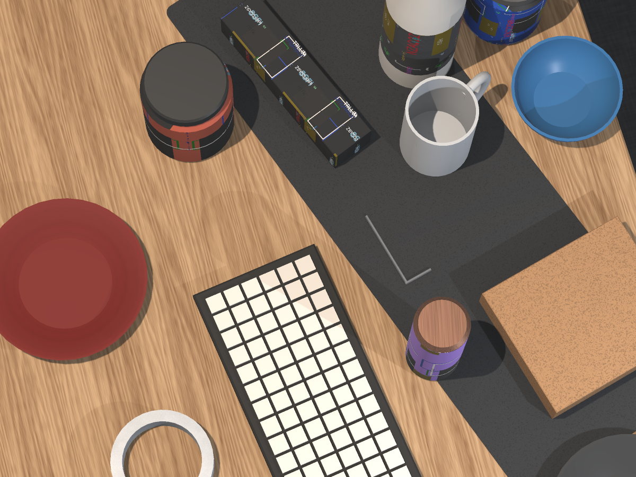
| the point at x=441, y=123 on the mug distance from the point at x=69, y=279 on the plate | 0.4m |
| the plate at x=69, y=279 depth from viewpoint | 2.1m |
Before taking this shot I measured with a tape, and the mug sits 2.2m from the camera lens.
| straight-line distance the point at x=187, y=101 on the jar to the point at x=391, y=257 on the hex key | 0.3m |
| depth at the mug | 2.2m |
